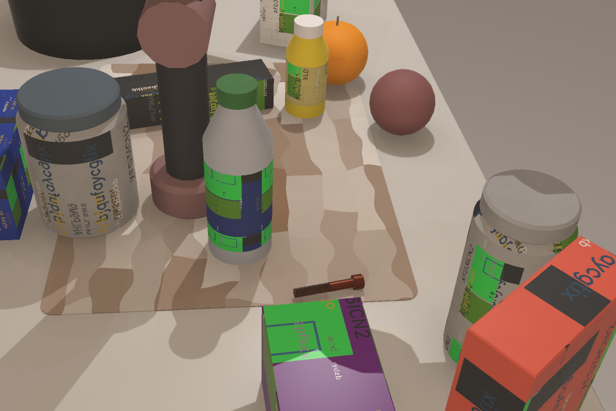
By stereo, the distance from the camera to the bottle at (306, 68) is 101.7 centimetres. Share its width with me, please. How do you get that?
Depth = 101.7 cm (as stated)
Opposite edges: (285, 65), (327, 67)
Size in pixels = √((327 − 285)² + (67 − 65)²) = 42 px
Focal length ≈ 720 px
Physical size = depth × size in pixels ÷ focal length = 101.7 × 42 ÷ 720 = 5.9 cm
